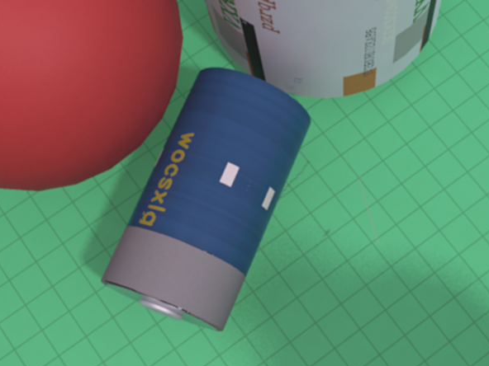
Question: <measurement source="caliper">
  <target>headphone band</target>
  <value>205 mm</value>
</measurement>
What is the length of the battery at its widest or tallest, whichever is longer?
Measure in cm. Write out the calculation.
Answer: Depth ≈ 21.5 cm
Edges: (158, 312), (266, 83)
Size in the image = sqrt((266 - 158)^2 + (312 - 83)^2) = 253 px
Focal length ≈ 860 px
Physical size = depth * size in the image / focal length = 21.5 * 253 / 860 = 6.3 cm
